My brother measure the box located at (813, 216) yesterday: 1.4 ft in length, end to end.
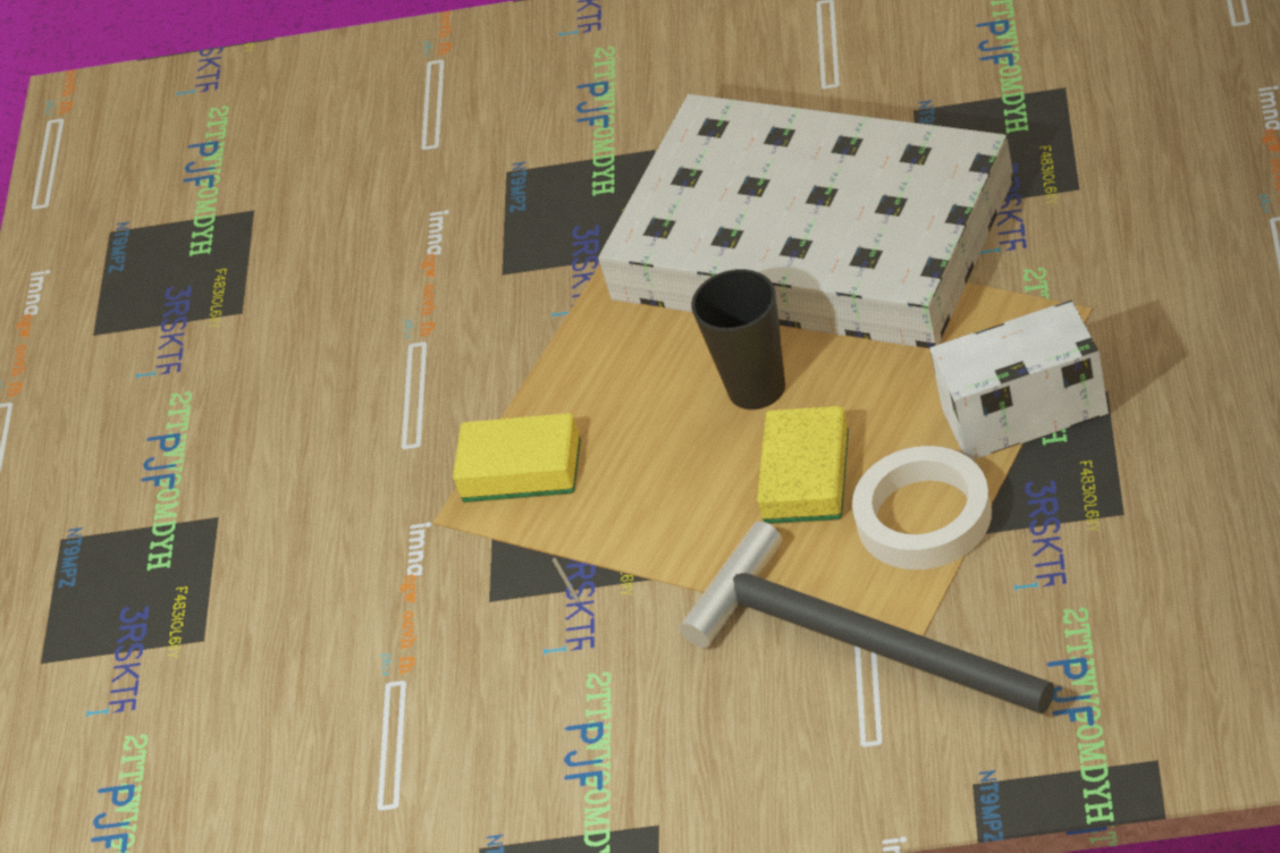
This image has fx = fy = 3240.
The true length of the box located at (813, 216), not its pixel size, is 1.4 ft.
